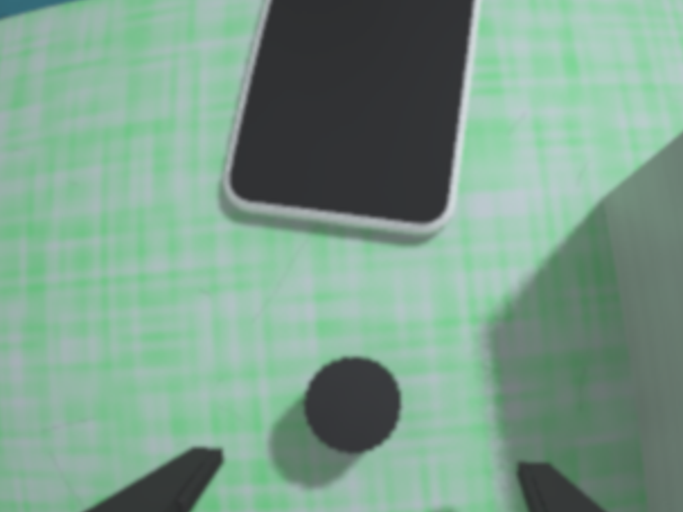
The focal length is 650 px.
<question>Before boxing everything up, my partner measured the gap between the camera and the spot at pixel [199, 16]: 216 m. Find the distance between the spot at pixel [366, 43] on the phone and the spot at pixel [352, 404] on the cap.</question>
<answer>112 mm</answer>
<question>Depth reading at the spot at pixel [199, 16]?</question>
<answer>About 216 mm, going by the photo. Is 216 m a typo?</answer>
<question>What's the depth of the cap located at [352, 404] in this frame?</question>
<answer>162 mm</answer>
